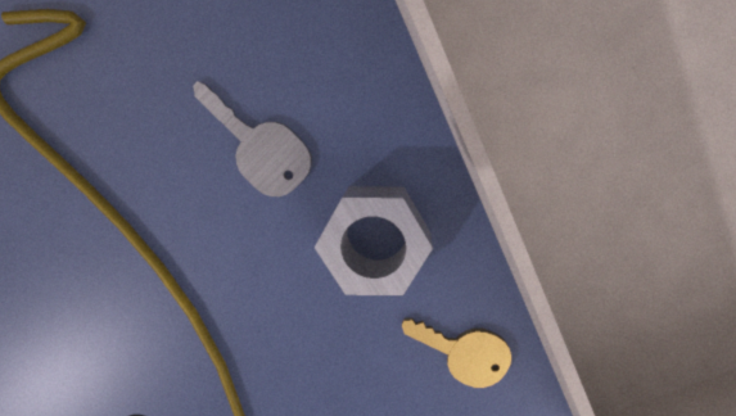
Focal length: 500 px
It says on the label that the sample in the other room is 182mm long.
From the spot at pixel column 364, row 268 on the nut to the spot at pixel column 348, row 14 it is 95mm.
